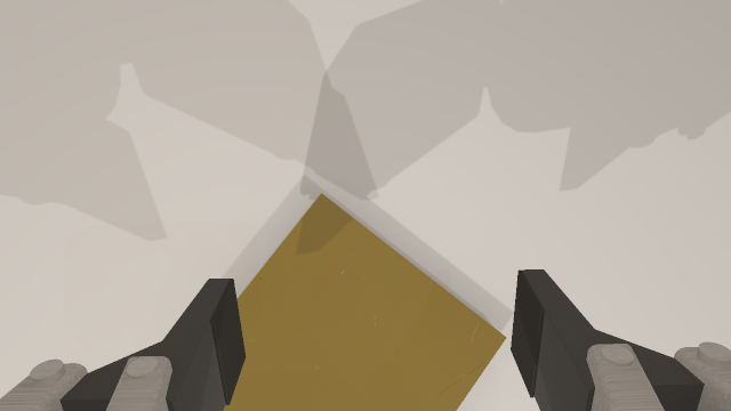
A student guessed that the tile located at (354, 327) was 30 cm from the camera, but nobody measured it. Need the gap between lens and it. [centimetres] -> 14 cm
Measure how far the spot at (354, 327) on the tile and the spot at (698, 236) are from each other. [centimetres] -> 11.7 cm
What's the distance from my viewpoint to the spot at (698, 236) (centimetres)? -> 16.1 cm
